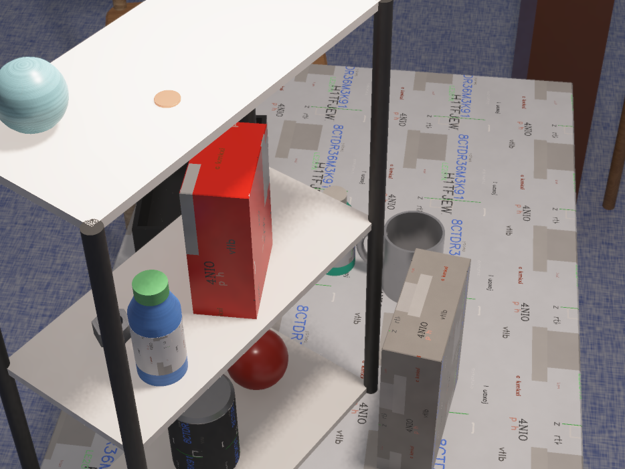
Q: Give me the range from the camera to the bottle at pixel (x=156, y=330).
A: roughly 101.3 centimetres
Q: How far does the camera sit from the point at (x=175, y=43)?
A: roughly 99.2 centimetres
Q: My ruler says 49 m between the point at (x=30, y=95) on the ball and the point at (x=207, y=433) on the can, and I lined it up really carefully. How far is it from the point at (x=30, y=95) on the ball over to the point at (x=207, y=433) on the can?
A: I think there's been a mix-up: it looks like 49 centimetres, not 49 m.
